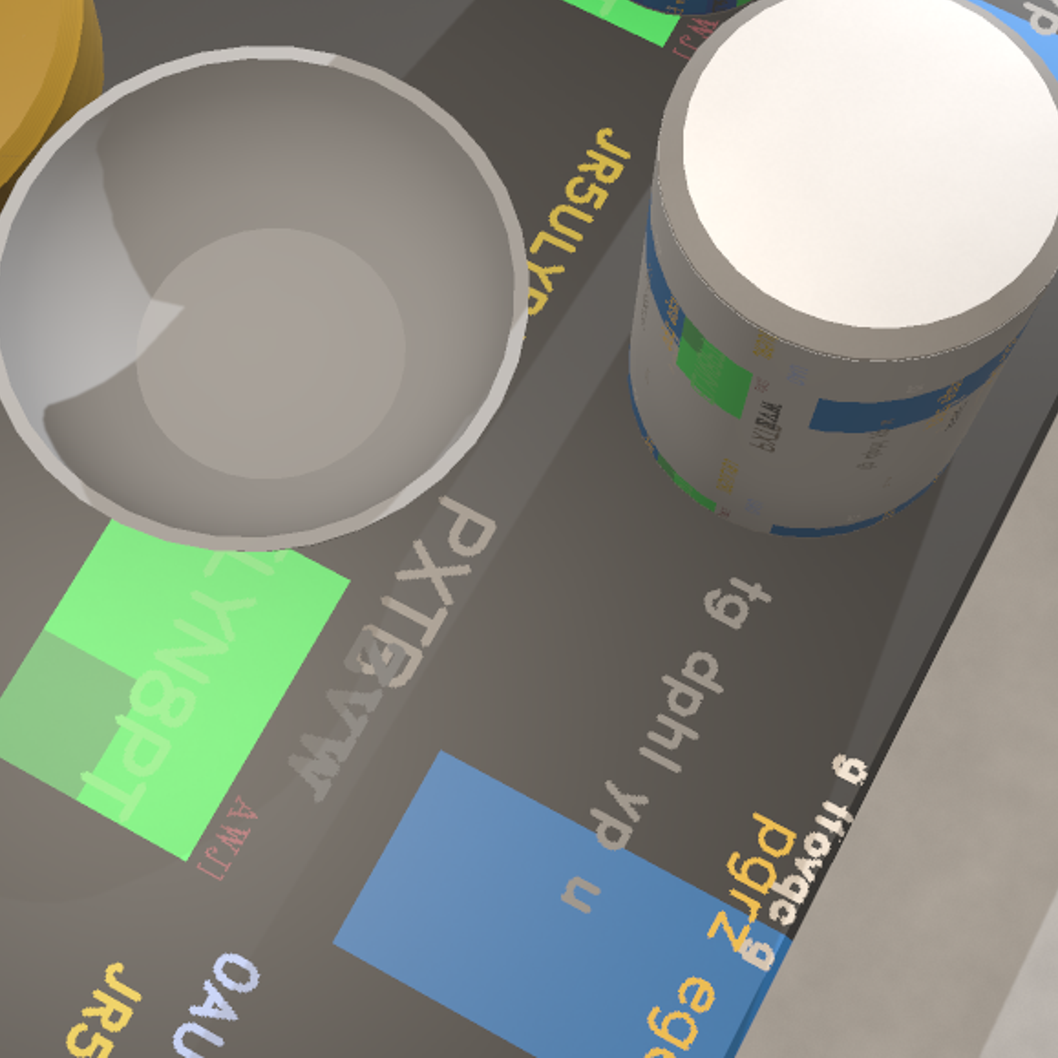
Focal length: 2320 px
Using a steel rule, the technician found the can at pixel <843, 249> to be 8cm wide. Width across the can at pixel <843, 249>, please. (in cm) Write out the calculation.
Physical span = 8.0 cm, as given
So the width is 8.0 cm.
